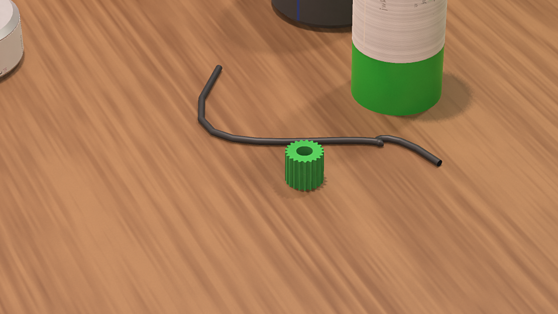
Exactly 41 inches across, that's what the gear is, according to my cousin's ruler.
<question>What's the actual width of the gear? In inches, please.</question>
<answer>That 41 inches doesn't fit this picture. I'd estimate 0.9 inches.</answer>
